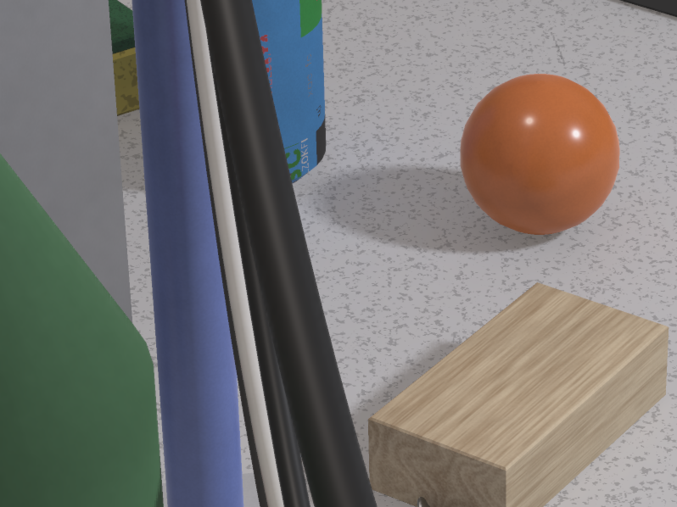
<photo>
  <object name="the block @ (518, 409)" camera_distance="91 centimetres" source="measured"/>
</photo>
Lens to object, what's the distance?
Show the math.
Depth = 91.0 cm (as stated)
No estimate is needed, so the answer is 91.0 cm.
